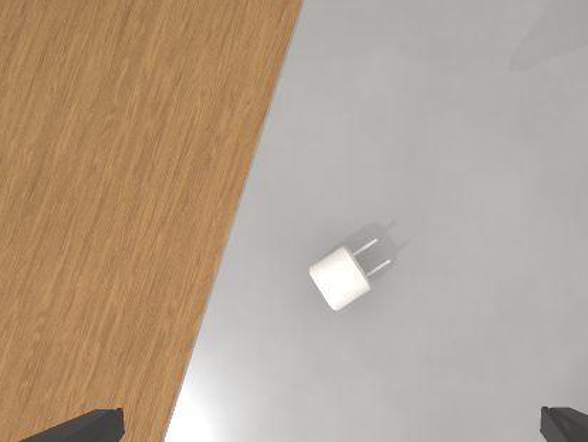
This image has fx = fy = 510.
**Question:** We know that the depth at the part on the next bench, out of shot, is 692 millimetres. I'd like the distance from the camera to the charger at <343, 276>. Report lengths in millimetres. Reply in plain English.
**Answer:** The camera is separated from the charger at <343, 276> by 257 millimetres.

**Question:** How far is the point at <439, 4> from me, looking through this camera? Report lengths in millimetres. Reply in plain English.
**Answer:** The point at <439, 4> sits 287 millimetres from the camera.

